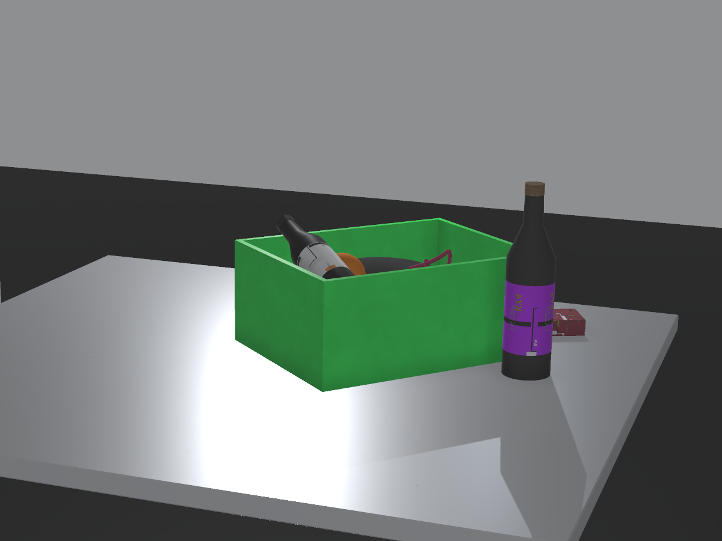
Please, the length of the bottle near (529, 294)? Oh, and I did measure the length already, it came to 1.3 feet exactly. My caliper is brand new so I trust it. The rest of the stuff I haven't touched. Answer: 1.3 feet
